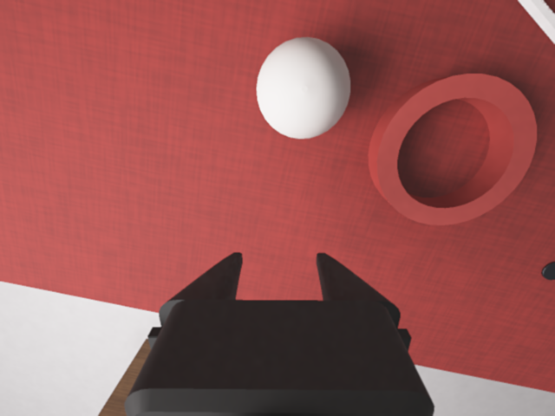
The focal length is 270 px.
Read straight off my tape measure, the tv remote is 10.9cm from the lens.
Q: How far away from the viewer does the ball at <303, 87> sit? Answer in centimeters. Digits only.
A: 14.6
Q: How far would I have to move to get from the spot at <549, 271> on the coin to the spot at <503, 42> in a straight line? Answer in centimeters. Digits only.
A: 19.8
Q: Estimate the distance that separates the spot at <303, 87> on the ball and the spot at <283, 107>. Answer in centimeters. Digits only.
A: 1.6
